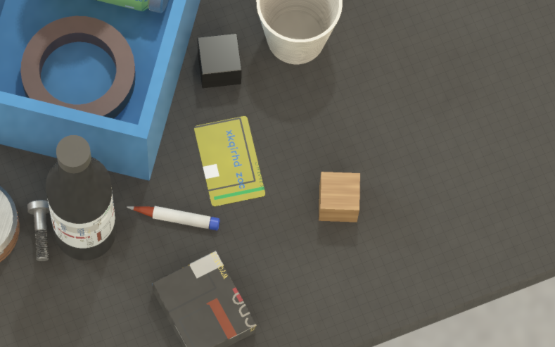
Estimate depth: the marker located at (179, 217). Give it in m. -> Roughly 2.31 m.
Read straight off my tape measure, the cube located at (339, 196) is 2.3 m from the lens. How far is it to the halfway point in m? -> 1.15 m.
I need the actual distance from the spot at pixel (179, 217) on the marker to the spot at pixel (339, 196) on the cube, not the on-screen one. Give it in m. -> Roughly 0.16 m.
